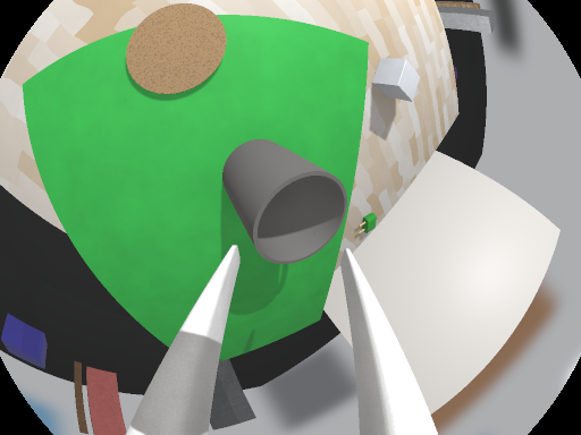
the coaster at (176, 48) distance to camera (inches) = 4
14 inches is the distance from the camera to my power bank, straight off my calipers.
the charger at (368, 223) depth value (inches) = 14
